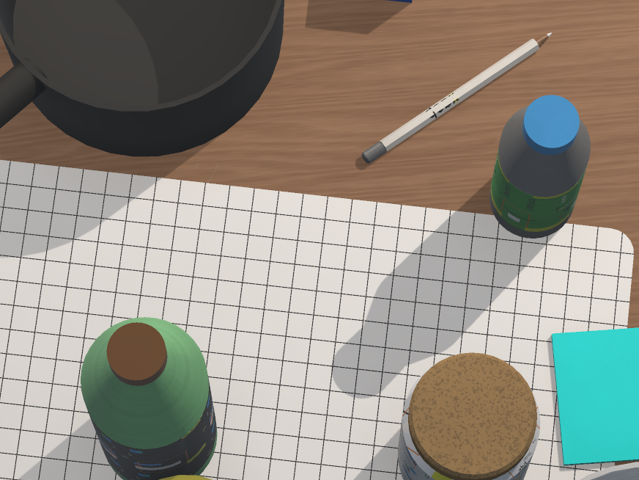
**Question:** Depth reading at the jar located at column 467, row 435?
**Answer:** roughly 1.51 meters

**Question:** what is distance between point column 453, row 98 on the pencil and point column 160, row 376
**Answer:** roughly 0.32 meters

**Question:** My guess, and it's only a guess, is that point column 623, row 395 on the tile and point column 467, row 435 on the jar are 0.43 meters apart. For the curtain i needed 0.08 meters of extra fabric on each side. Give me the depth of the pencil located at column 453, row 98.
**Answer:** roughly 1.68 meters

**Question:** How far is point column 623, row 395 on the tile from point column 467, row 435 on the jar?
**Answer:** roughly 0.15 meters

